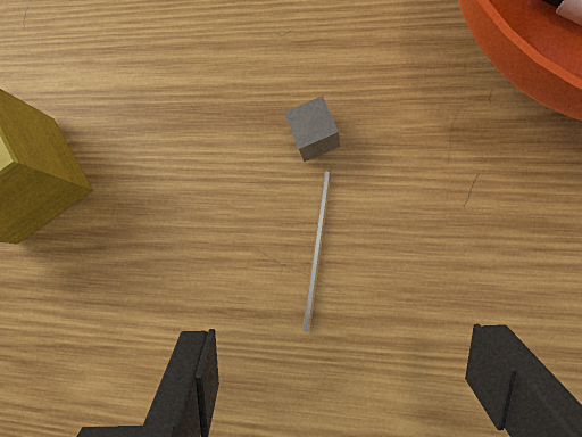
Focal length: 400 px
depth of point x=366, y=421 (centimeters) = 17.8
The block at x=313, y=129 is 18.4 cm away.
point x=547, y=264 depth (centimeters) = 17.7
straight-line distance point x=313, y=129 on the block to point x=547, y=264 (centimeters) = 12.2
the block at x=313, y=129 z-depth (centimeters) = 18.4
